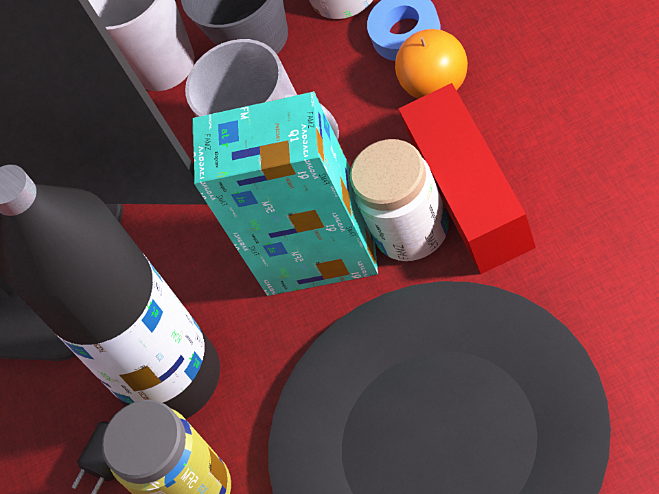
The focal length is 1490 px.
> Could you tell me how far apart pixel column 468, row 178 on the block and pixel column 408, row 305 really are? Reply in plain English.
Somewhere around 11.2 centimetres.
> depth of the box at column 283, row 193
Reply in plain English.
Its depth is about 112 centimetres.
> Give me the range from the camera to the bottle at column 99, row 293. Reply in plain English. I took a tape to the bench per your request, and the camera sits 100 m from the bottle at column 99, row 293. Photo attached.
I think there's been a mix-up: it looks like 104.2 centimetres, not 100 m.
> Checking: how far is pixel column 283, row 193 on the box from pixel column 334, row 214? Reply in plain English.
Approximately 5.1 centimetres.
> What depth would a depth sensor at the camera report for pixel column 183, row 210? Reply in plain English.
It's roughly 132 centimetres from the lens.
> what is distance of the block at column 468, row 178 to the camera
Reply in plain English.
It's 119.3 centimetres away.
